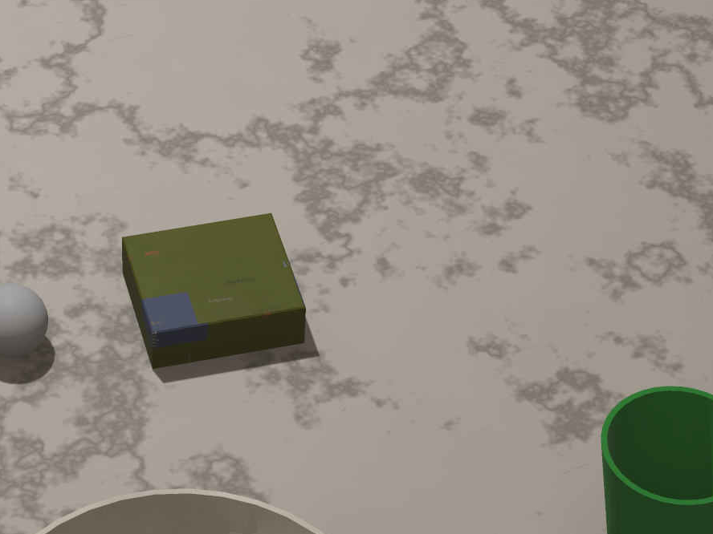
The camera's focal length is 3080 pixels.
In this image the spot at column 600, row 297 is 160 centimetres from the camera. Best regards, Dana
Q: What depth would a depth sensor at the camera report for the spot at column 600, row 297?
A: 160 centimetres
